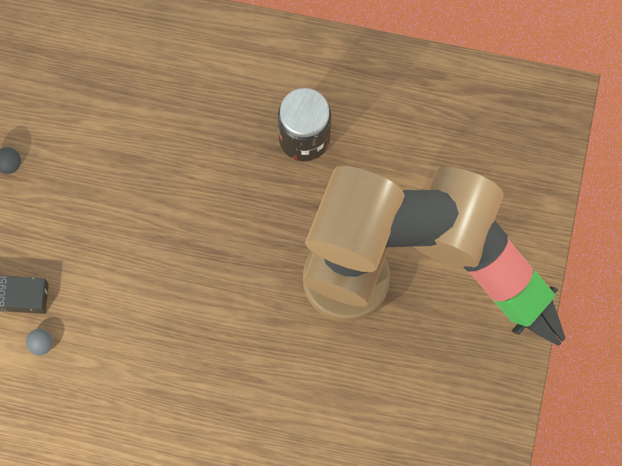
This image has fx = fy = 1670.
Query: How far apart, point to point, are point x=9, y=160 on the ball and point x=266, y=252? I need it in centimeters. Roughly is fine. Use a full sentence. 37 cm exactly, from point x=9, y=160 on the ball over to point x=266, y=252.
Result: Between point x=9, y=160 on the ball and point x=266, y=252, the distance is 37 cm.
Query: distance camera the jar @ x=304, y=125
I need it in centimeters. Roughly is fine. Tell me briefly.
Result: The jar @ x=304, y=125 sits 220 cm from the camera.
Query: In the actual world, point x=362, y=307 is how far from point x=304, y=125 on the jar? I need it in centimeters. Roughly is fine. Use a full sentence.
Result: Measured point to point, point x=304, y=125 on the jar and point x=362, y=307 are 25 cm apart.
